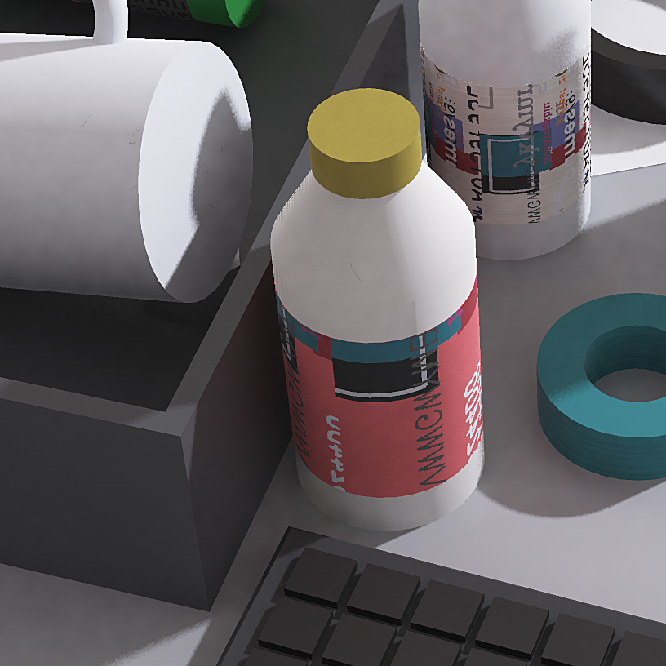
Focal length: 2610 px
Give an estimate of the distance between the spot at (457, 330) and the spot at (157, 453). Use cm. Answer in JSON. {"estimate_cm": 9}
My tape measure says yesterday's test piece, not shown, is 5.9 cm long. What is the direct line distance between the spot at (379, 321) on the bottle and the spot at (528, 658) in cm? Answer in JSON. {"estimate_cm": 10.1}
